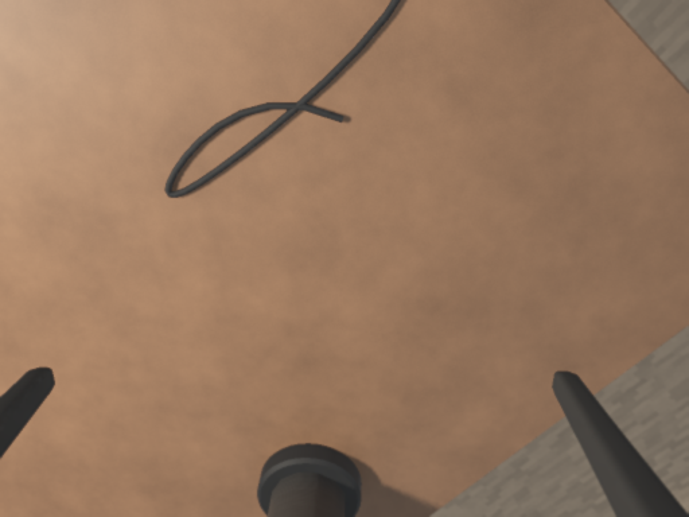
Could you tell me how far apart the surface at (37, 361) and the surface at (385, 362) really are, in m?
0.282 meters
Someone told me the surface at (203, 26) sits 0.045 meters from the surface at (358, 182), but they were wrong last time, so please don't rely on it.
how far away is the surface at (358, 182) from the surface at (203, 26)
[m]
0.138 meters
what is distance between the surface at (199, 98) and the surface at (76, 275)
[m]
0.169 meters
